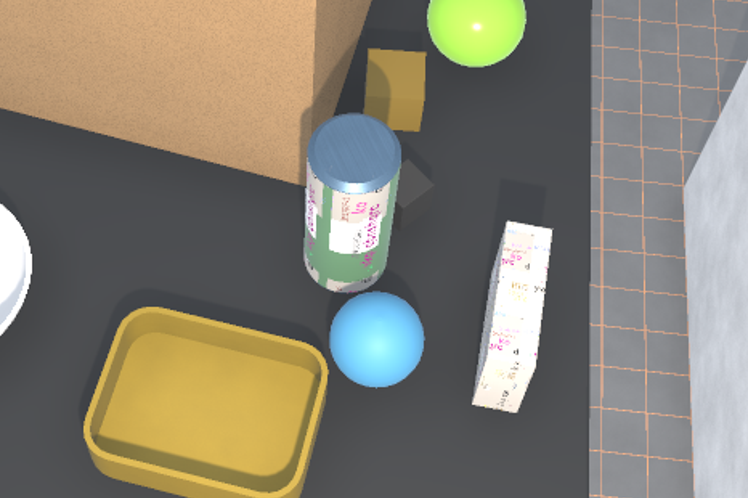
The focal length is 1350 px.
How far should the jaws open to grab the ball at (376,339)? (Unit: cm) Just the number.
5.5
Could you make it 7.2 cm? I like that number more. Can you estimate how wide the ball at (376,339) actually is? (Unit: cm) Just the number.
5.5
